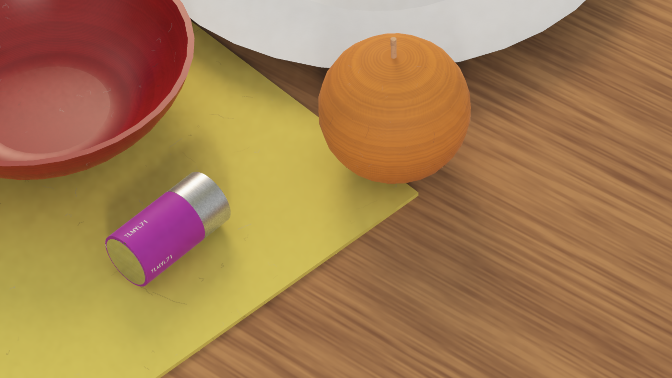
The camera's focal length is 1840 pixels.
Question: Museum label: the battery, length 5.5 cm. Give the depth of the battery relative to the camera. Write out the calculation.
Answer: Real size = 5.5 cm (as stated)
Opposite edges: (117, 268), (219, 187)
Size in the image = √((219 − 117)² + (268 − 187)²) = 130 px
Depth = focal length × real size ÷ size in the image = 1840 × 5.5 ÷ 130 = 77.8 cm
